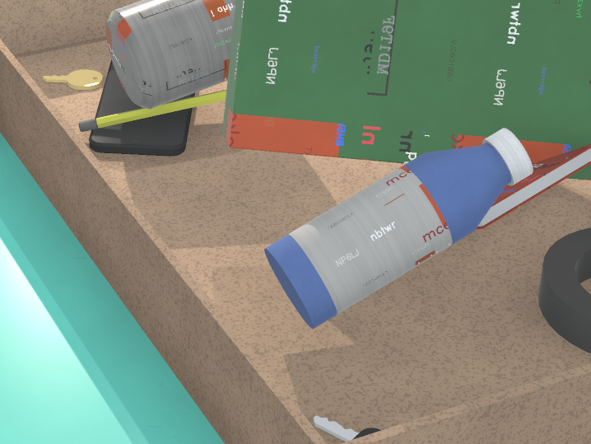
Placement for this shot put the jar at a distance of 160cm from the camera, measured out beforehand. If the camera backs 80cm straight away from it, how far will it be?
240cm
